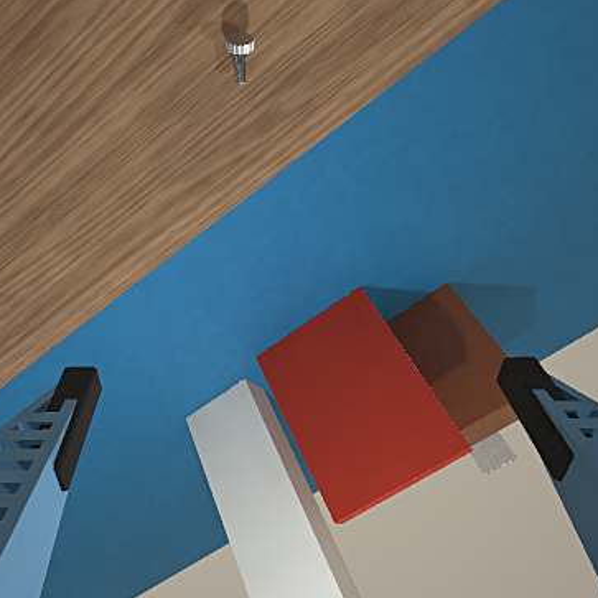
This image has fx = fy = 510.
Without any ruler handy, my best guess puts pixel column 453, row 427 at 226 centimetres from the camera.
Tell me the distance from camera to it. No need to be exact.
It's roughly 190 centimetres from the lens.
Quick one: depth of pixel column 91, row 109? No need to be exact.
34 centimetres or so.
